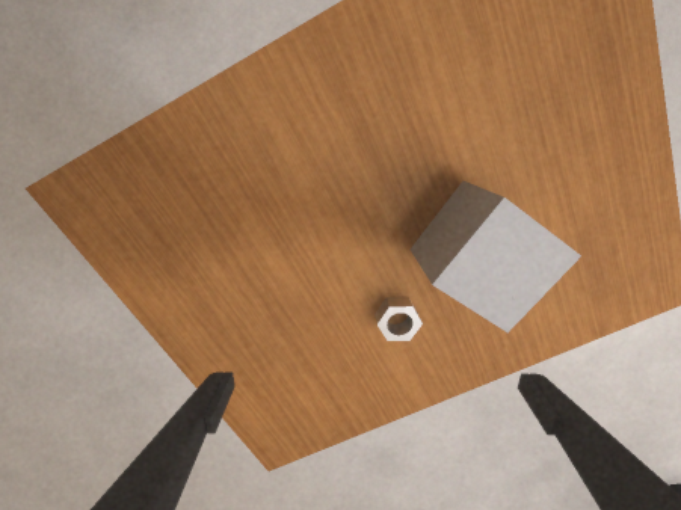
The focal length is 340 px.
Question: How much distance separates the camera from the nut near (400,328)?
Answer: About 22.7cm.

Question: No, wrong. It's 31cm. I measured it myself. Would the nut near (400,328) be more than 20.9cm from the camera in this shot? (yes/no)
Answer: Yes.

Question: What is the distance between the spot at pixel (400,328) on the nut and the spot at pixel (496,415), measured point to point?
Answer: About 16.4cm.

